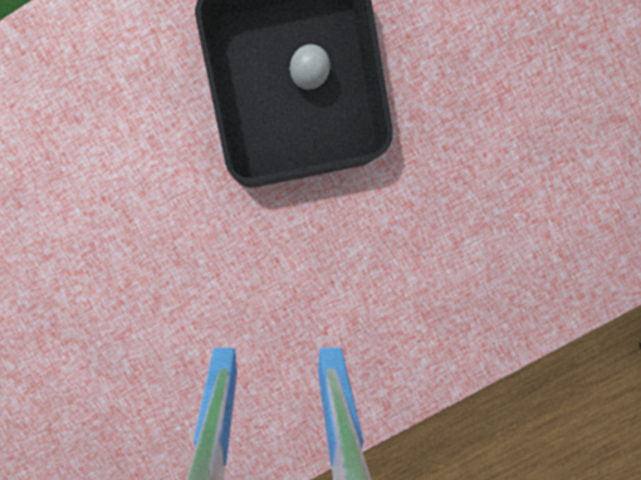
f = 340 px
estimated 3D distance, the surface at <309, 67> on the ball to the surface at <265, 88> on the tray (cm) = 6.9
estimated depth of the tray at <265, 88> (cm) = 43.6
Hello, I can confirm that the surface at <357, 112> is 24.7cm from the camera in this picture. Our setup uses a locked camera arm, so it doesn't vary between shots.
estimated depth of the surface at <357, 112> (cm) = 24.7
